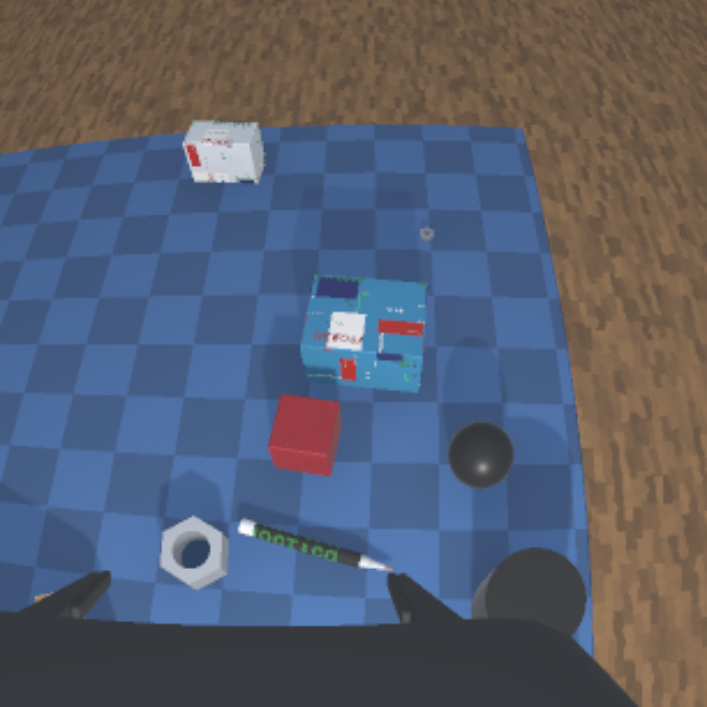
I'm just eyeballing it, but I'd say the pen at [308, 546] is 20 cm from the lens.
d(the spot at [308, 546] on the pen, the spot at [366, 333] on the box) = 13.9 cm.
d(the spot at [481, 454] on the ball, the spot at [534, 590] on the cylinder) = 8.9 cm.
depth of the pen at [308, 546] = 38.3 cm.
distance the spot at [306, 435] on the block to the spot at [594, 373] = 109.3 cm.
